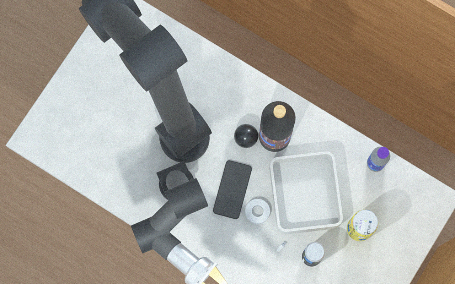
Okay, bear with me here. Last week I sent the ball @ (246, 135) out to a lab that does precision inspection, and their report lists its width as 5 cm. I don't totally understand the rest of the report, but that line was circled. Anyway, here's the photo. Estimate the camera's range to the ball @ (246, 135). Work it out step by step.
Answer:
Actual span ≈ 5.0 cm (your figure)
Edges: (234, 135), (258, 135)
Span in pixels = 258 − 234 = 24 px
Focal length ≈ 1110 px
Depth = focal length × actual span ÷ span in pixels = 1110 × 5.0 ÷ 24 = 231.2 cm
